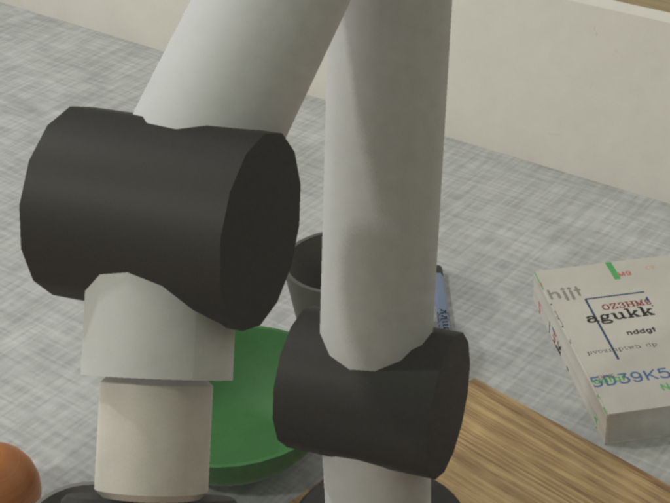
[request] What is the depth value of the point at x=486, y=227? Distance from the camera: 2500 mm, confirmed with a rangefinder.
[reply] 2500 mm
